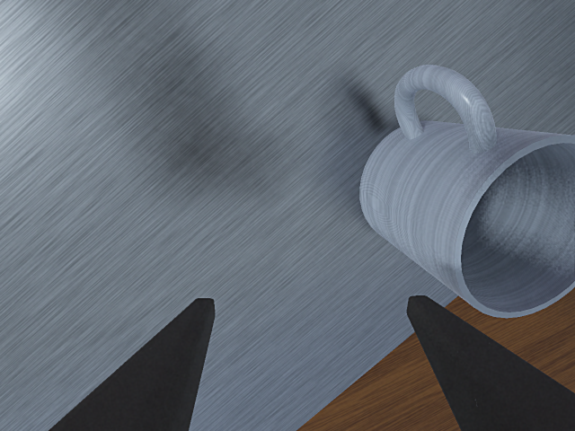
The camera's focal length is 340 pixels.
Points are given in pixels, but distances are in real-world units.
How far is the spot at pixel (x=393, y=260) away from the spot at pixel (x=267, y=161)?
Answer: About 11.4 centimetres.
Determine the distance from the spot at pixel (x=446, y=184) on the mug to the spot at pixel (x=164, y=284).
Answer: About 16.2 centimetres.
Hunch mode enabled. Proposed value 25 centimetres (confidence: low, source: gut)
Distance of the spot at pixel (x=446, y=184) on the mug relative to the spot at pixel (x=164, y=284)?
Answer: About 16.2 centimetres.
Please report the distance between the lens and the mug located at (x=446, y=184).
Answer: About 14.3 centimetres.
